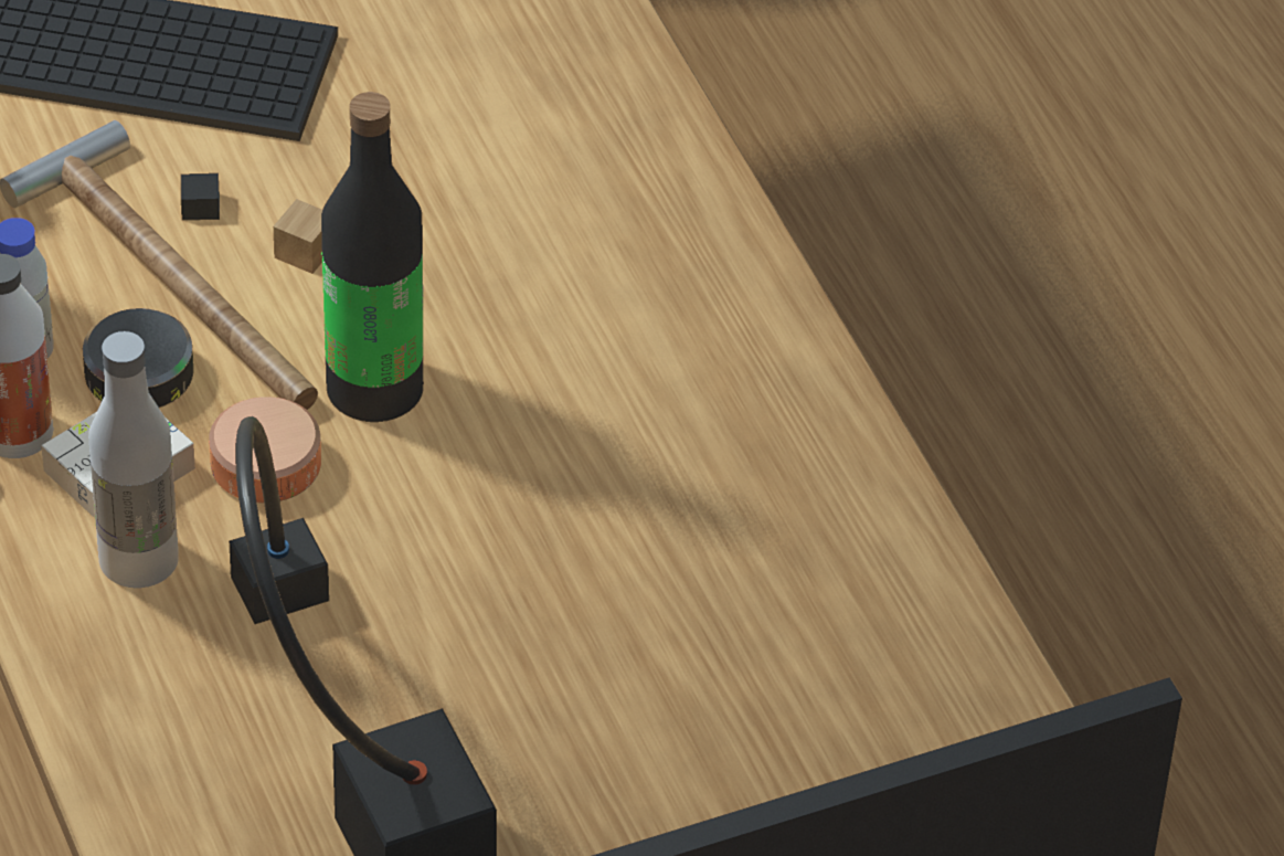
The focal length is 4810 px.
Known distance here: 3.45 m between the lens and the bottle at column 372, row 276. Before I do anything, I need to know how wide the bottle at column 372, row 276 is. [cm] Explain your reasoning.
Distance = 345.0 cm (as stated)
Edges: (323, 257), (422, 256)
Size in the image = √((422 − 323)² + (257 − 256)²) = 99 px
Physical size = distance × size in the image / focal length = 345.0 × 99 / 4810 = 7.1 cm
